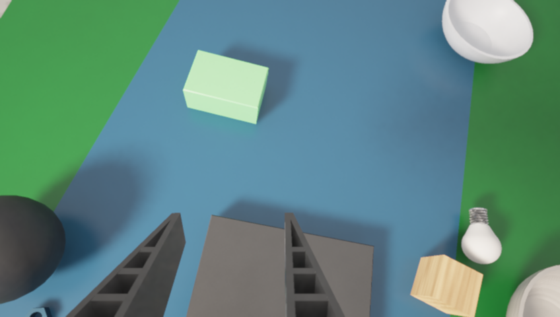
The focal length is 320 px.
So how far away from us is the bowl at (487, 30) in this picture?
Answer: about 370 millimeters
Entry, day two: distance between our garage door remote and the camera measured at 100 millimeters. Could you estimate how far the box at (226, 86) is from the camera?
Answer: about 271 millimeters
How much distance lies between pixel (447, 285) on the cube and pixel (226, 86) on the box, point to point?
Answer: about 229 millimeters
